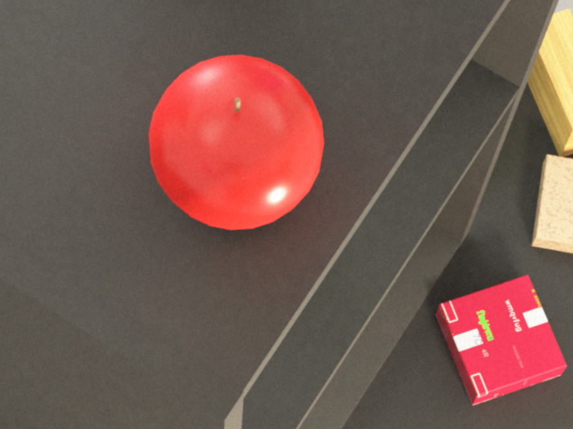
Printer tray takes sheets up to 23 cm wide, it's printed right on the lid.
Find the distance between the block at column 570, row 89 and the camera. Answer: I'd say 146.1 cm.
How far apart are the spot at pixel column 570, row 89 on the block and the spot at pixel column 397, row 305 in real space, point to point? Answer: Straight line: 22.6 cm.
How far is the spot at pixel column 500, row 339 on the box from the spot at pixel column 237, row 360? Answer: I get 65 cm.
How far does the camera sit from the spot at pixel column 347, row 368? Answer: Approximately 141.6 cm.
